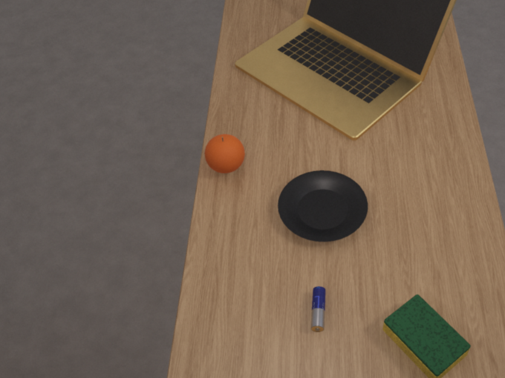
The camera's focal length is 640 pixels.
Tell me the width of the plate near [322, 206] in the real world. 16.1 cm.
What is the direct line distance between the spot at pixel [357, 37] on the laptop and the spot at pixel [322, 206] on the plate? 47.2 cm.
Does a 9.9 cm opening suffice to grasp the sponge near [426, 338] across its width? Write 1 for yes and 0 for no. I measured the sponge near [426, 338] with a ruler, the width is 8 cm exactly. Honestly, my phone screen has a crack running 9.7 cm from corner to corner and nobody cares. 1.
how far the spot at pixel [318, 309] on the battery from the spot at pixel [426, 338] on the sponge 17.1 cm.
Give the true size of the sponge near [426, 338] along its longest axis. 11.7 cm.
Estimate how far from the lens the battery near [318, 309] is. 100.2 cm.
